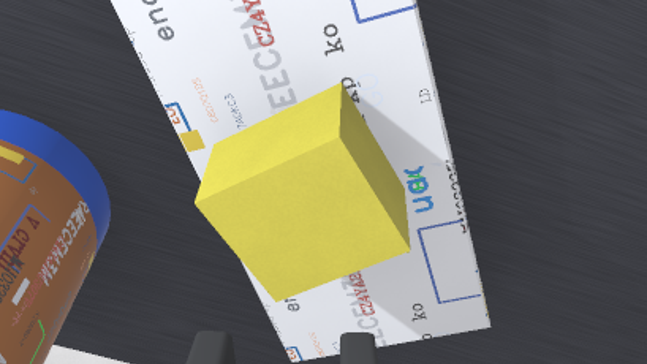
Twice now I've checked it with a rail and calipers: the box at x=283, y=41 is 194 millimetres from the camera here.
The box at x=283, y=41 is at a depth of 194 millimetres.
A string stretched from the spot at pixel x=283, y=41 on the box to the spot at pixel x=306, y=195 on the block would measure 46 millimetres.
